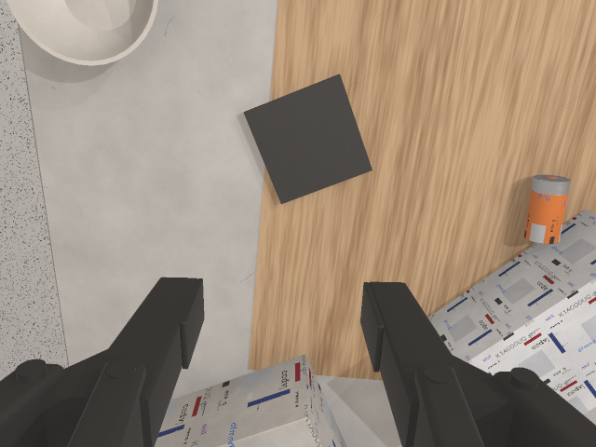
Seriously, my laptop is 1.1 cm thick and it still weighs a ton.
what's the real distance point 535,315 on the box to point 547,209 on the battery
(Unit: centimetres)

The distance is about 8.4 cm.

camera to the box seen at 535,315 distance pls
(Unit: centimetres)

It's about 33.3 cm away.

